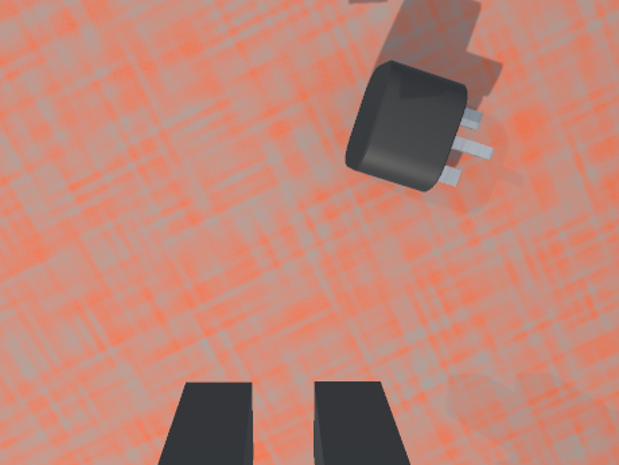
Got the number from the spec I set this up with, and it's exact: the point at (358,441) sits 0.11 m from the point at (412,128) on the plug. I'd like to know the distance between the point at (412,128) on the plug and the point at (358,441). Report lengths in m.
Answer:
0.11 m.
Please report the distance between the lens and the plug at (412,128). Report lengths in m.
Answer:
0.172 m.
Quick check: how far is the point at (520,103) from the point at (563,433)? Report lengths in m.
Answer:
0.146 m.
